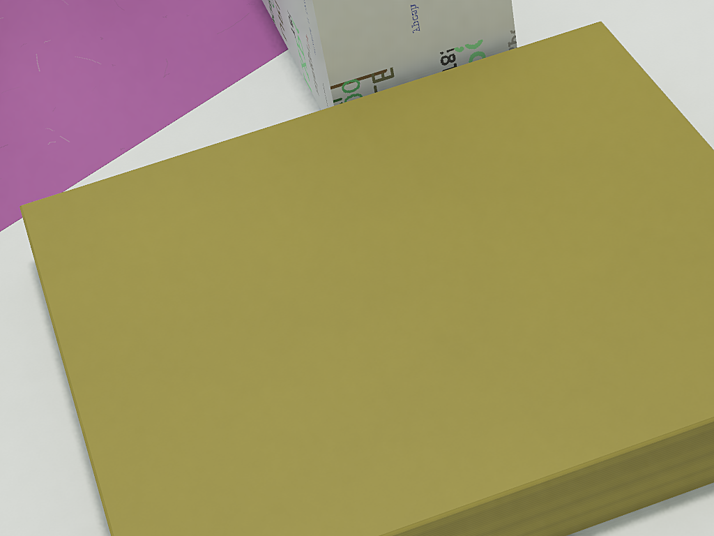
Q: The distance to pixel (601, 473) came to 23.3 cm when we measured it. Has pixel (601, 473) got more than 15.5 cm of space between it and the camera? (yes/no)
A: yes
